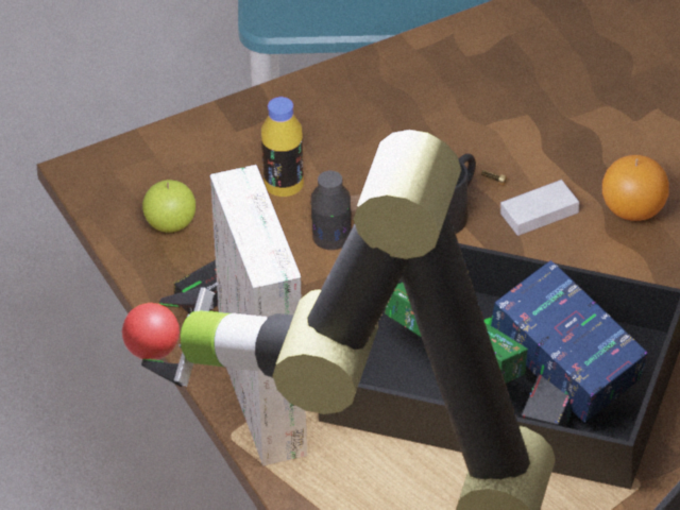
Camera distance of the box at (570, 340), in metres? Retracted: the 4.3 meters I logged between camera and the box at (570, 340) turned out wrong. 4.8
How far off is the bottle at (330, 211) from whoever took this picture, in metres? 5.01
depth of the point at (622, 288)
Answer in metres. 4.91
